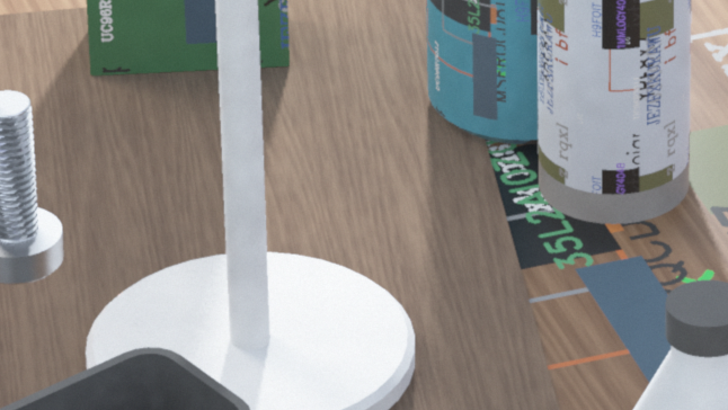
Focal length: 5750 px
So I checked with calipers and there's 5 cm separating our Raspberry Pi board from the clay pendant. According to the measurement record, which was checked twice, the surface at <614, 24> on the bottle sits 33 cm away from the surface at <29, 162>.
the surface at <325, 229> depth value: 285 cm.
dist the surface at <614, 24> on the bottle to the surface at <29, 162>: 33 cm.
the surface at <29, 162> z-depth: 262 cm.
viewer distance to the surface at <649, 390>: 238 cm.
